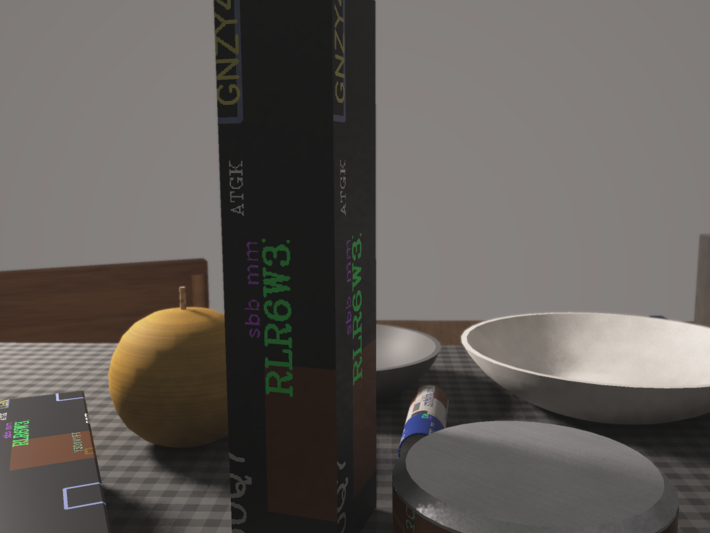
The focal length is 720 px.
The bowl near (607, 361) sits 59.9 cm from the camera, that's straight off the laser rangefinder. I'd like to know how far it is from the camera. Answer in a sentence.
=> The depth of the bowl near (607, 361) is 59.9 cm.
